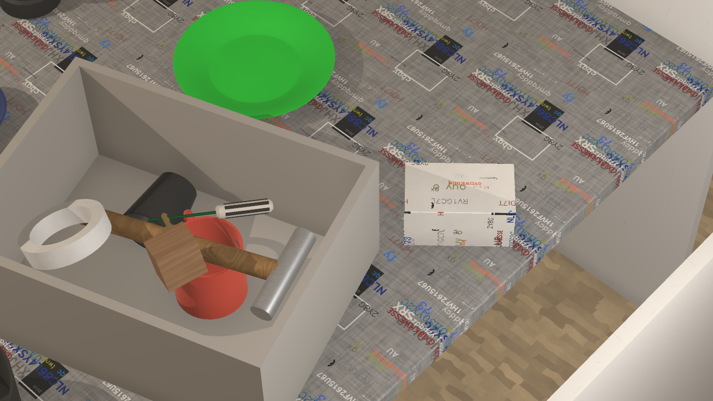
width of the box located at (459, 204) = 0.13 m
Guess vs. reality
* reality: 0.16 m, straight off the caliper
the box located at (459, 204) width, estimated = 0.16 m
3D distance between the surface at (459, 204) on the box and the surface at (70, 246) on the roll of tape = 0.56 m
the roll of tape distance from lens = 2.12 m
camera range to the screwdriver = 2.23 m
